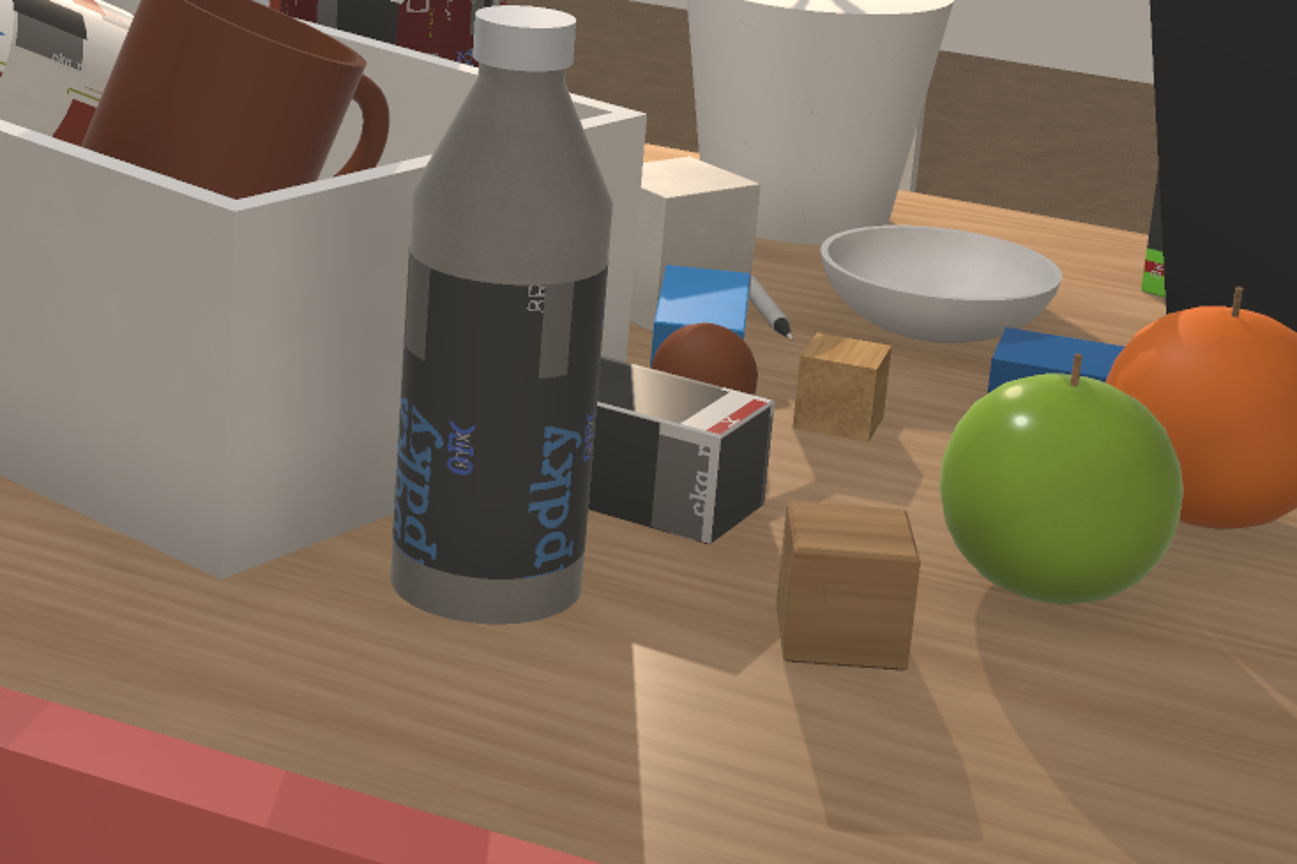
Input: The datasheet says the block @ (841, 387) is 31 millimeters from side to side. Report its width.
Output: 31 millimeters wide.
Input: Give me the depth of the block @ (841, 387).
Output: That's 894 millimeters.
